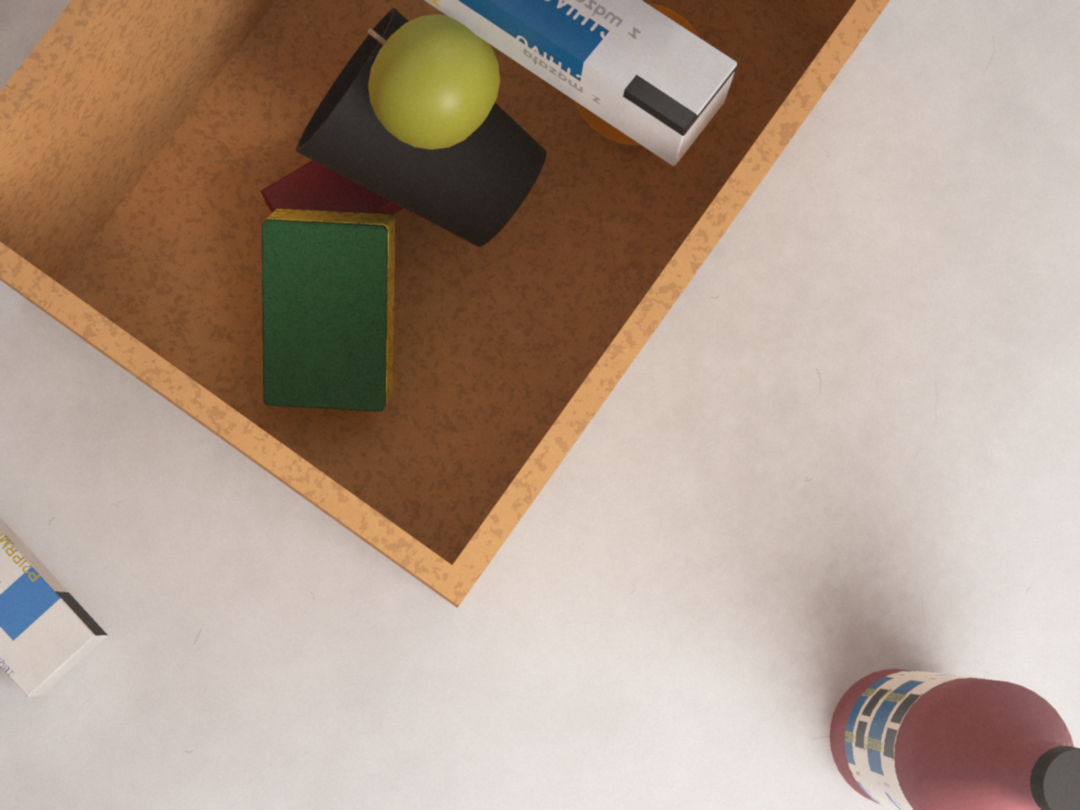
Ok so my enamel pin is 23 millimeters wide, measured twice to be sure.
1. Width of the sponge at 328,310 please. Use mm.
70
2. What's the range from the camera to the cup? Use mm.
942
